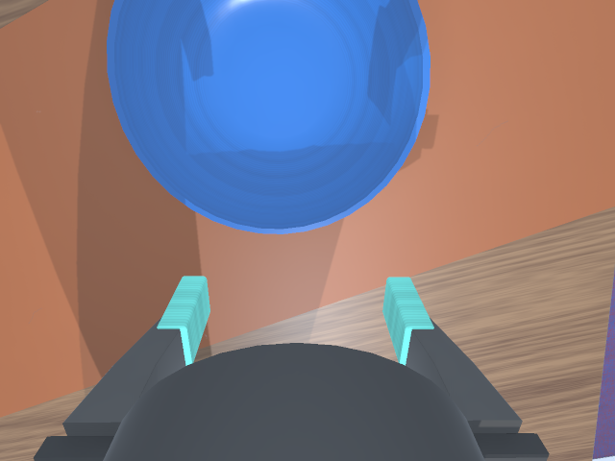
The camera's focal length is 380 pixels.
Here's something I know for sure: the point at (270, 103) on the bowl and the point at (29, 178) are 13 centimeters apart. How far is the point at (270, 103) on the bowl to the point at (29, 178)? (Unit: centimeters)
13 cm
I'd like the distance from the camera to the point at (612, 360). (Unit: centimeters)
101.4 cm
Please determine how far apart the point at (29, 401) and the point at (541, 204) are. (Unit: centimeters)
35.7 cm
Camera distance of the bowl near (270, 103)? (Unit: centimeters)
17.3 cm
